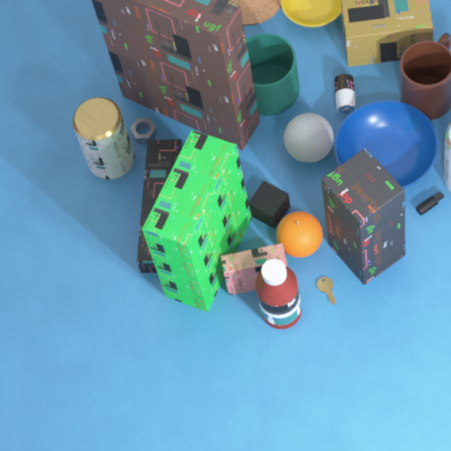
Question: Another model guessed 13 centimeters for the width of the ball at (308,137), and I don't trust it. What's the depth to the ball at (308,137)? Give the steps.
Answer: True size ≈ 6.4 cm
Edge pixels: (284, 138), (333, 138)
Size in pixels = 333 - 284 = 49 px
Focal length ≈ 1570 px
Distance from the camera = focal length * true size / size in pixels = 1570 * 6.4 / 49 = 205.1 cm
